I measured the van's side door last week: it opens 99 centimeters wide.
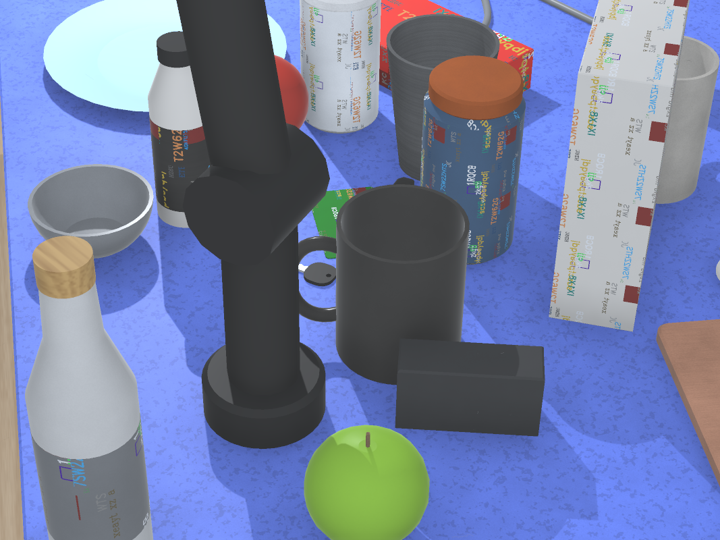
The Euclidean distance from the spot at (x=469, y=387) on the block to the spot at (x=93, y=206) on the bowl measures 36.4 centimeters.
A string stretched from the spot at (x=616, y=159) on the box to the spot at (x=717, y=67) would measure 20.1 centimeters.
